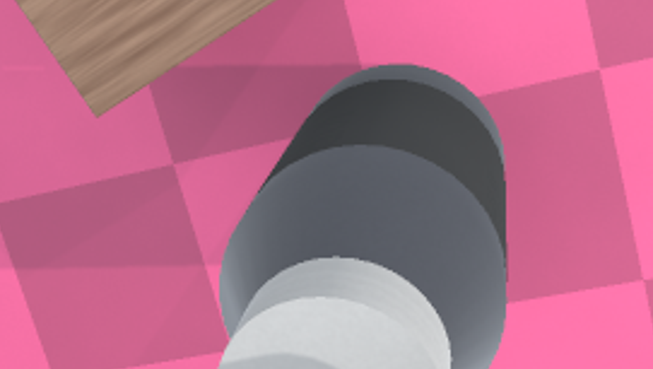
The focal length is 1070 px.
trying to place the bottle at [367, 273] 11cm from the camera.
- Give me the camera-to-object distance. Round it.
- Approx. 14cm.
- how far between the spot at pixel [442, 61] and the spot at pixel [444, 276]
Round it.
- Approx. 8cm.
